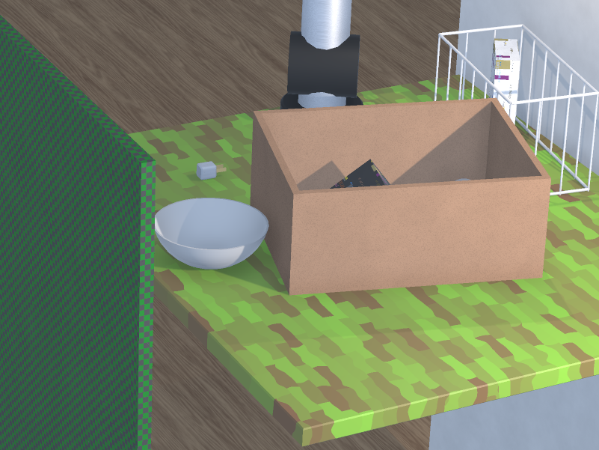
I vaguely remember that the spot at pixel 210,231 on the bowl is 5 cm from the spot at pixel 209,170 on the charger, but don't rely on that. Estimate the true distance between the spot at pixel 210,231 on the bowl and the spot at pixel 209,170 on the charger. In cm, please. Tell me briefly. Estimated: 21 cm.
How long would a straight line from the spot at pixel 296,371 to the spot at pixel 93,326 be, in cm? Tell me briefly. Roughly 36 cm.
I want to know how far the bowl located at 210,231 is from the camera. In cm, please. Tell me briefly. Close to 419 cm.
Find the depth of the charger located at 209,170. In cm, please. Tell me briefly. Maybe 438 cm.
